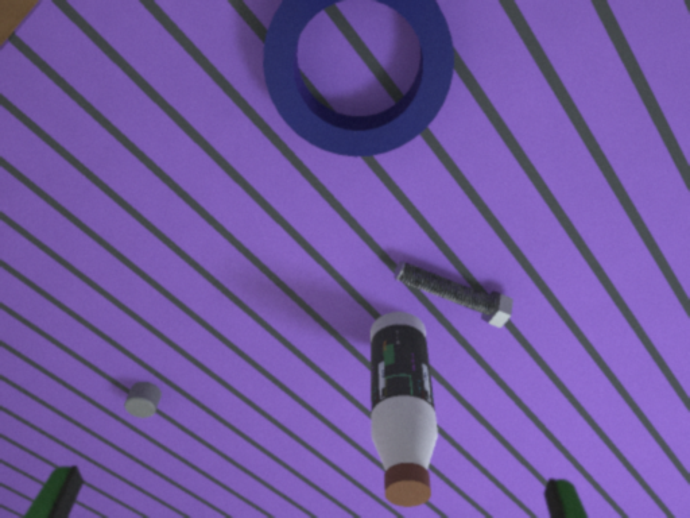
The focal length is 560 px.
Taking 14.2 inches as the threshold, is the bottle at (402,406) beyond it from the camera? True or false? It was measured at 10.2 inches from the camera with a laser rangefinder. False.
